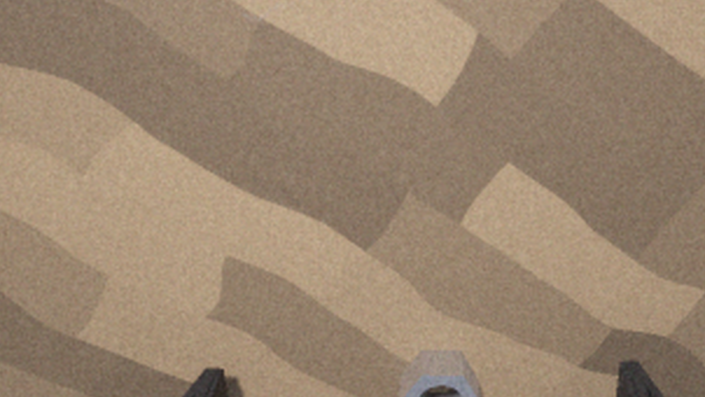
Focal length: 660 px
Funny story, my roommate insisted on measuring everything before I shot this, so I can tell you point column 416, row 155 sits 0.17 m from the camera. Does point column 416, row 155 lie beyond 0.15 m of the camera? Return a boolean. true
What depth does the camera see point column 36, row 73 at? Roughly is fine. Depth: 0.17 m.
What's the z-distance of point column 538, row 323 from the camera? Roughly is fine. The camera is 0.19 m from point column 538, row 323.
